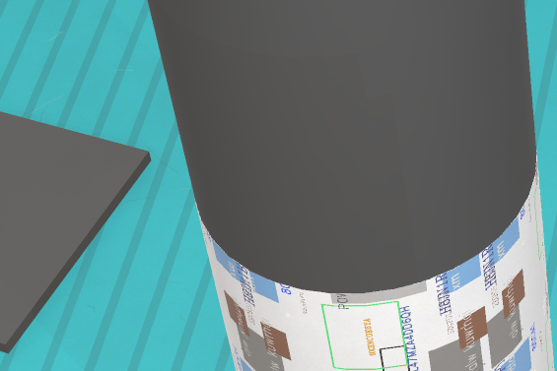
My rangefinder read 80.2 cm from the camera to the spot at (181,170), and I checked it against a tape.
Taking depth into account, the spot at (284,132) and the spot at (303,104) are 1.1 cm apart.
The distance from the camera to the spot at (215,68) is 49.8 cm.
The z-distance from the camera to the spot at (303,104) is 49.4 cm.
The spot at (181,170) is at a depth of 80.2 cm.
